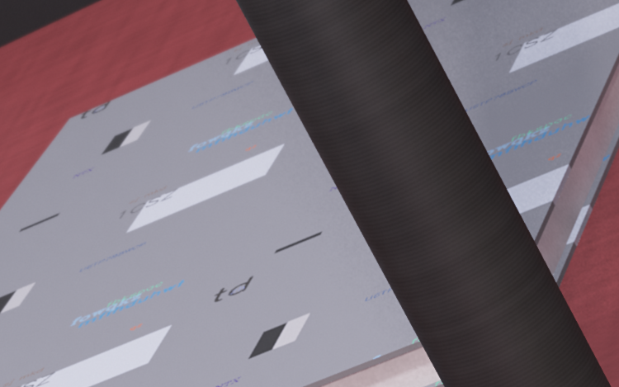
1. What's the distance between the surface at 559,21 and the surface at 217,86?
about 115 mm
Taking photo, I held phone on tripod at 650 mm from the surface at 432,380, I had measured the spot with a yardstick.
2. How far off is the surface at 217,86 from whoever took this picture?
about 873 mm
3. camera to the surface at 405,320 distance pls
about 659 mm
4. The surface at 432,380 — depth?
650 mm
